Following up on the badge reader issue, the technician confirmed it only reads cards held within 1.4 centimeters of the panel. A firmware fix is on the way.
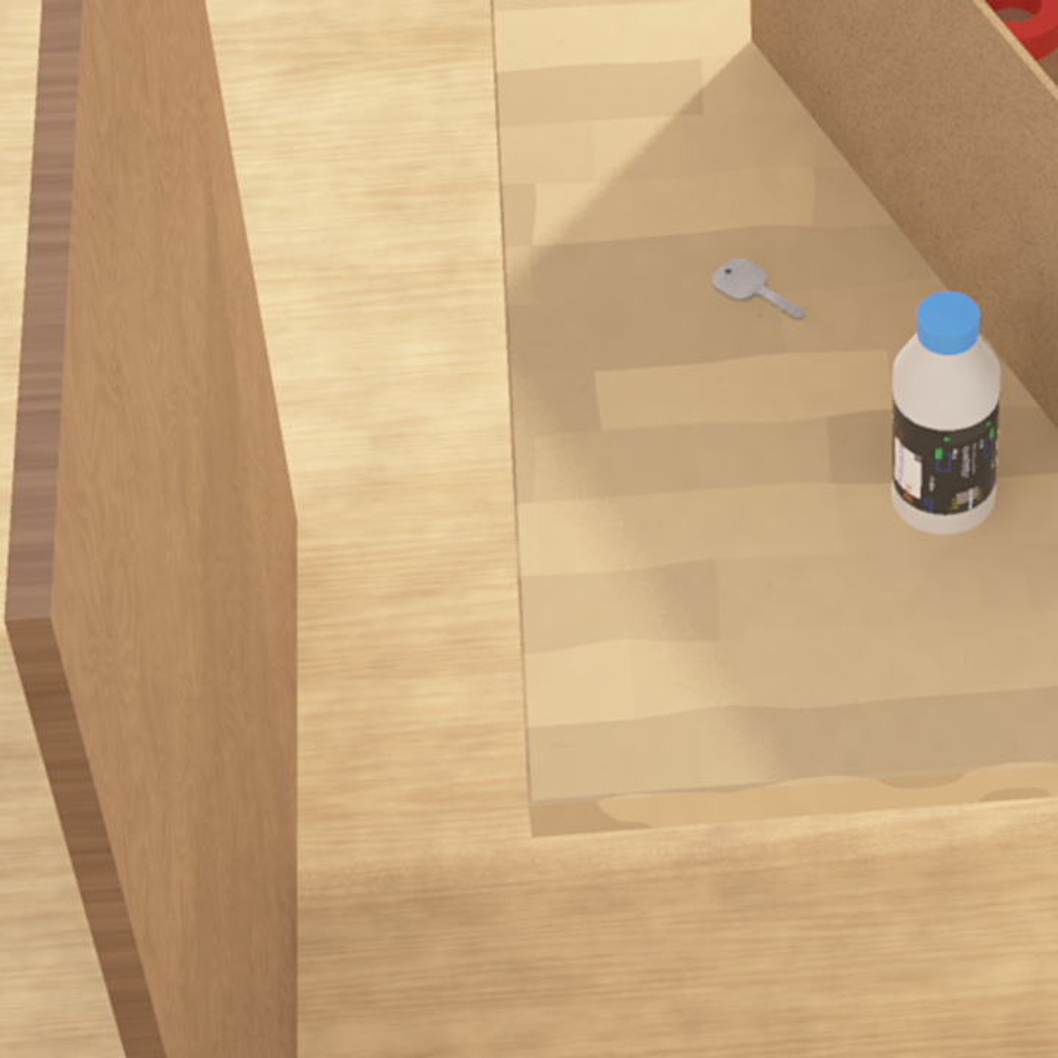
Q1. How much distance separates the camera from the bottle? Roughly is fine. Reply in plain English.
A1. The camera is separated from the bottle by 186 centimeters.

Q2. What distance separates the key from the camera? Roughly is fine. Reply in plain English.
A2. Along the camera's viewing axis, the key is 203 centimeters out.

